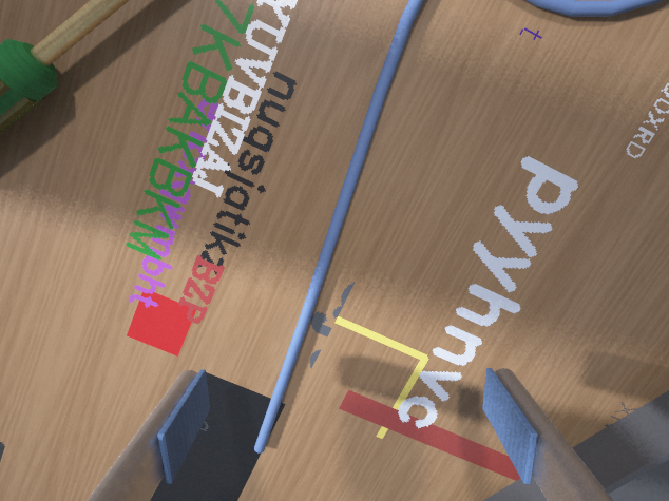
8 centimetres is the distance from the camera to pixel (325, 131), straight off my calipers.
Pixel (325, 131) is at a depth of 8 centimetres.
